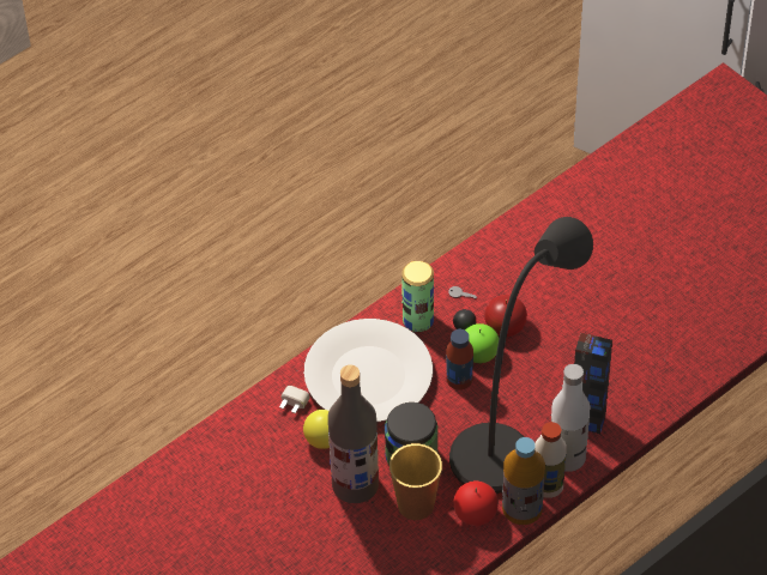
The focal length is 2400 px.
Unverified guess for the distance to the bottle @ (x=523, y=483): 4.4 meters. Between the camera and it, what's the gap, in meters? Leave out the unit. 3.73
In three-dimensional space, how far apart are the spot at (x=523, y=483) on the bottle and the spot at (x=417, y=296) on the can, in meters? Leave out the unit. 0.42
